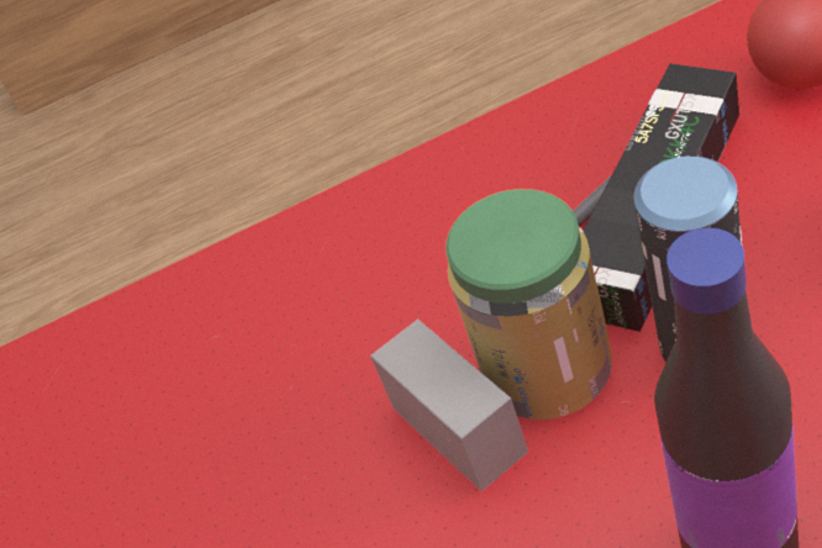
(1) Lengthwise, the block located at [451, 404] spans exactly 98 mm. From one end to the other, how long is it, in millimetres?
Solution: 98 mm
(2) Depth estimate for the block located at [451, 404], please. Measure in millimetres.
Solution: ~709 mm
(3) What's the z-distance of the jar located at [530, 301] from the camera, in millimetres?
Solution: ~679 mm
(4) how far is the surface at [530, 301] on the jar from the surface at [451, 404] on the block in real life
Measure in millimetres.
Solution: ~77 mm
